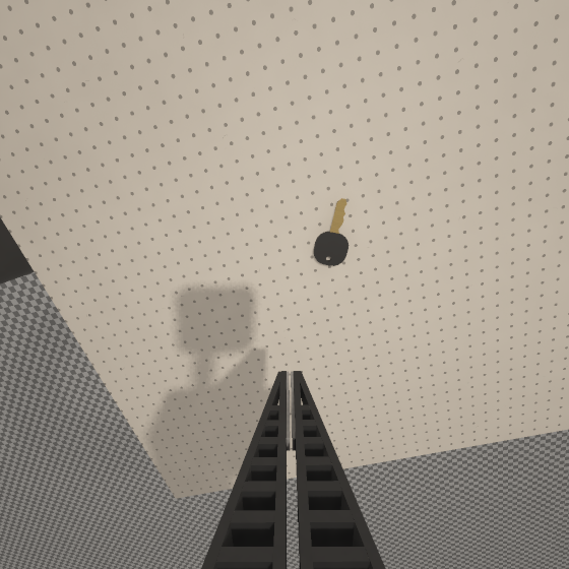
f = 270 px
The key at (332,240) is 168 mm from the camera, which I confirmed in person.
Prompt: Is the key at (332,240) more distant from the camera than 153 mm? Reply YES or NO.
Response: YES.

